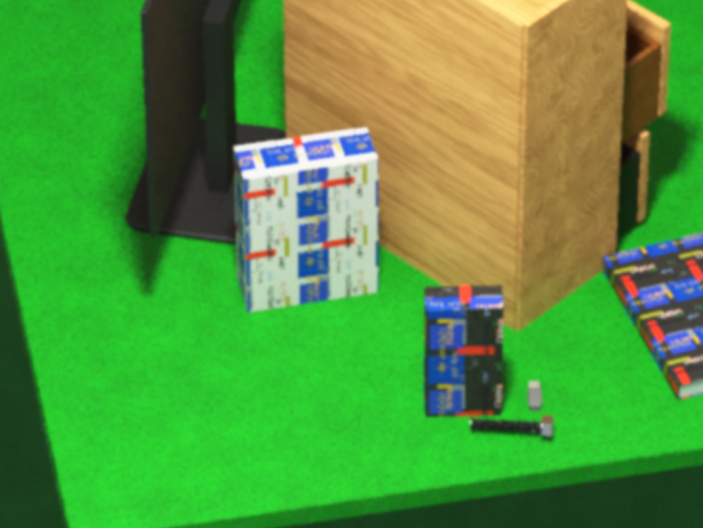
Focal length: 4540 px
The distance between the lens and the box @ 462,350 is 17.3 feet.
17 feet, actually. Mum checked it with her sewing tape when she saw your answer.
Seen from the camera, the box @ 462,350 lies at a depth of 17 feet.
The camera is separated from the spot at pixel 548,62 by 16.8 feet.
